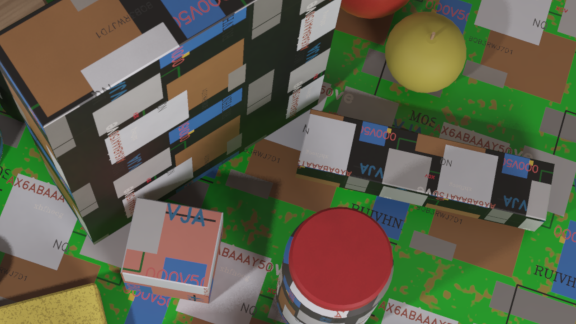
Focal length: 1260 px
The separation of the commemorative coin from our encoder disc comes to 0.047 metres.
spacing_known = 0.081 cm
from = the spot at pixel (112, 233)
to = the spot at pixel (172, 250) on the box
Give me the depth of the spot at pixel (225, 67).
0.786 metres.
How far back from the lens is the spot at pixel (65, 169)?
0.769 metres.
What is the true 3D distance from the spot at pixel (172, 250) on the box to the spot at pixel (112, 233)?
About 0.081 metres, going by the photo. Is 0.081 cm a typo?
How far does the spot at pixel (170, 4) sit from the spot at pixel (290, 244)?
0.209 metres.
